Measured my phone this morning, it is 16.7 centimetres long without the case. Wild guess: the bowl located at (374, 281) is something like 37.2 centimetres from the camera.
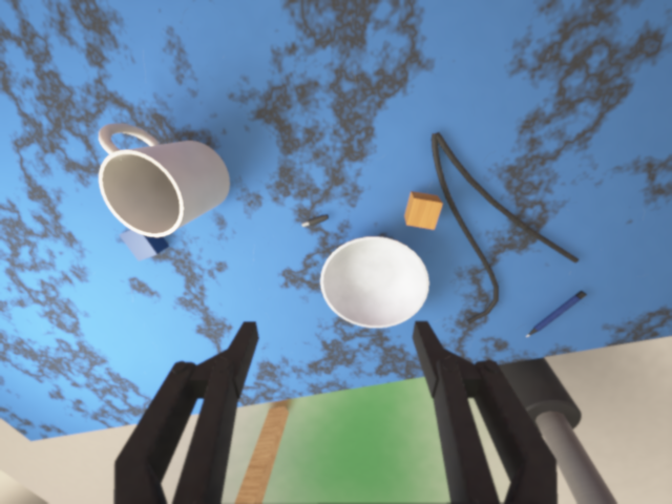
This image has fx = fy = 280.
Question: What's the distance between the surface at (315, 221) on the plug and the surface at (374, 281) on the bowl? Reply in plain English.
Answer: Straight-line distance, the surface at (315, 221) on the plug to the surface at (374, 281) on the bowl: 12.2 centimetres.

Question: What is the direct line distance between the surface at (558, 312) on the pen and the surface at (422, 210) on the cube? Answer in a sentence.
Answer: A string stretched from the surface at (558, 312) on the pen to the surface at (422, 210) on the cube would measure 24.9 centimetres.

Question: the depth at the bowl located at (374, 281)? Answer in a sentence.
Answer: The camera sees the bowl located at (374, 281) at a depth of 40.1 centimetres.

